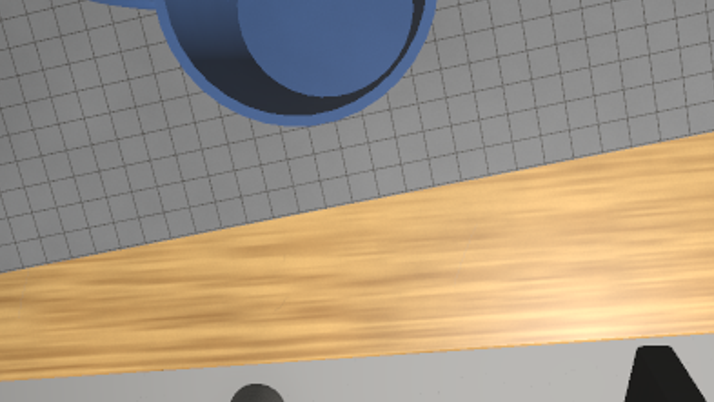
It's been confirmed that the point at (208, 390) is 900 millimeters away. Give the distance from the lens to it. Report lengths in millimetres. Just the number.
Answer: 900
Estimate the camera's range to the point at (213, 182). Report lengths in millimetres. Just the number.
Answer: 244
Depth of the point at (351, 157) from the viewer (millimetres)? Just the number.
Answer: 241
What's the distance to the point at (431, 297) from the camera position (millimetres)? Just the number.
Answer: 251
